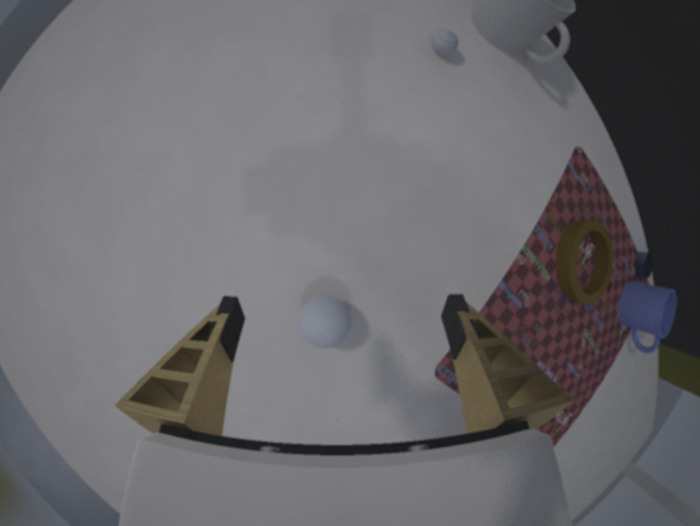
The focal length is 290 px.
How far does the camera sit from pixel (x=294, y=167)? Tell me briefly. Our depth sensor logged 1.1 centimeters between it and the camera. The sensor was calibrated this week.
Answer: About 23.4 centimeters, going by the photo. Is 1.1 centimeters a typo?
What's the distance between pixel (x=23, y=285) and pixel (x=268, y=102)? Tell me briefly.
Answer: It comes to 40.8 centimeters.
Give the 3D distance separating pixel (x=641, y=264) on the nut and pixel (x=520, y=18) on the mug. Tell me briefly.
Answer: Approximately 38.5 centimeters.
